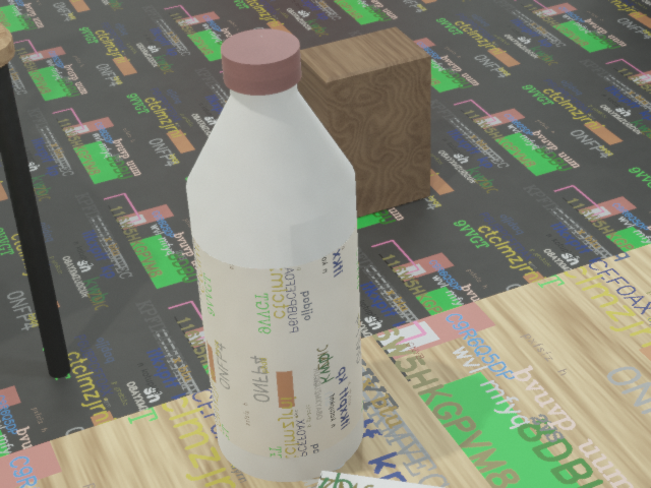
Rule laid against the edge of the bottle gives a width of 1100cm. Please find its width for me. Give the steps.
1100cm can't be right, so I'll go by the picture.
Depth ≈ 52.3 cm
Opposite edges: (196, 260), (357, 250)
Apparent span = sqrt((357 - 196)^2 + (260 - 250)^2) = 161 px
Focal length ≈ 1280 px
Physical span = depth * apparent span / focal length = 52.3 * 161 / 1280 = 6.6 cm
